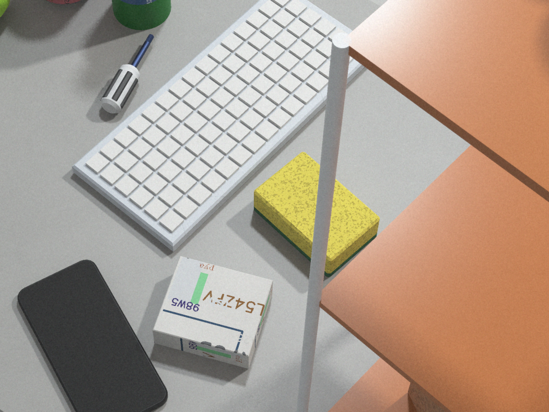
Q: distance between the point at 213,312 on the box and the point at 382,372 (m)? 0.155
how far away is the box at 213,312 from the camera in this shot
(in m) 1.096
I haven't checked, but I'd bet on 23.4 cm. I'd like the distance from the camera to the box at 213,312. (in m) 1.096
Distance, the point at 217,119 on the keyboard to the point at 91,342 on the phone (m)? 0.254
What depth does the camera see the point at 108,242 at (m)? 1.161
